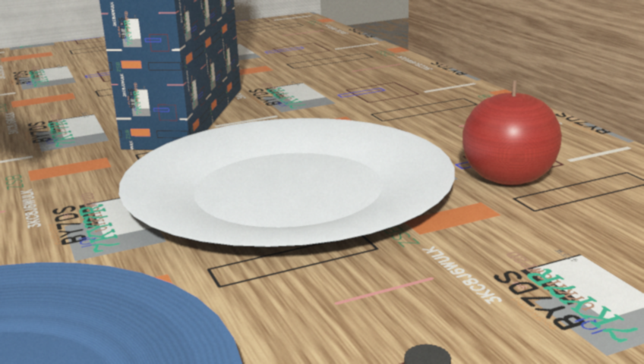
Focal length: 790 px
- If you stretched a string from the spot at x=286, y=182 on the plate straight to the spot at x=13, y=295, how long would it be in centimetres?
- 20.2 cm.
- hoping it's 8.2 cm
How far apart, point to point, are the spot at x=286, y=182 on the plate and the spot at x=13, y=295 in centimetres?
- 20.2 cm.
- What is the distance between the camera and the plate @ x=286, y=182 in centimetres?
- 54 cm.
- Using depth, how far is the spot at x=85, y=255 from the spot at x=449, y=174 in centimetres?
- 23.3 cm.
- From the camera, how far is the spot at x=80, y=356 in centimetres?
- 35.9 cm.
